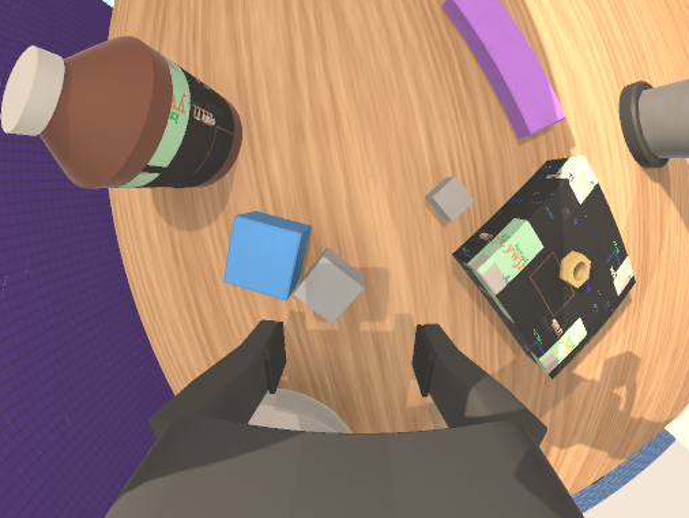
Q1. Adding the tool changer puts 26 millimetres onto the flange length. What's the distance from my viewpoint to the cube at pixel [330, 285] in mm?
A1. 167 millimetres

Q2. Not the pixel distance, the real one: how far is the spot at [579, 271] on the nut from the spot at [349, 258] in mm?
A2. 156 millimetres

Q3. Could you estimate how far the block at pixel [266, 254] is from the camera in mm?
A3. 155 millimetres

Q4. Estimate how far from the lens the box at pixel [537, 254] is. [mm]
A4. 145 millimetres

